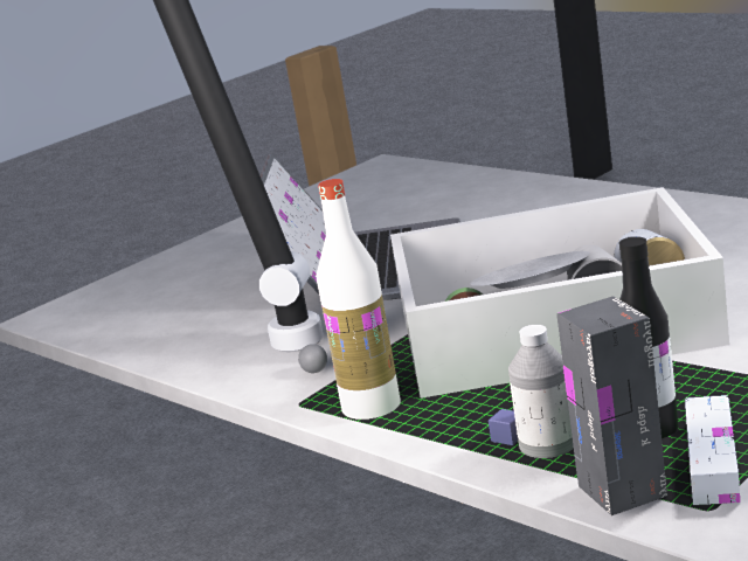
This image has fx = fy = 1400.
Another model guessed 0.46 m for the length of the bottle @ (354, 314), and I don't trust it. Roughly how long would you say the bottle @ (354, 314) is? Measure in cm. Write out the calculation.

Distance from the camera: about 171.3 cm
Edges: (330, 179), (372, 417)
Apparent span = sqrt((372 - 330)^2 + (417 - 179)^2) = 242 px
True span = distance from the camera * apparent span / focal length = 171.3 * 242 / 1400 = 29.6 cm
